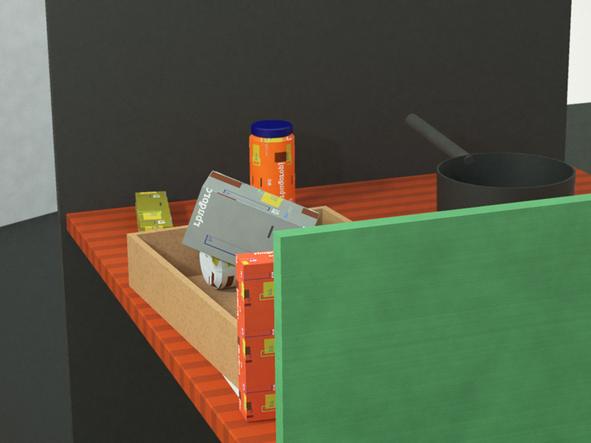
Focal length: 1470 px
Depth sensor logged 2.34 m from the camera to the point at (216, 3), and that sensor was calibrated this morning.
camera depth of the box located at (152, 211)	2.23 m.
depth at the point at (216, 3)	2.34 m.
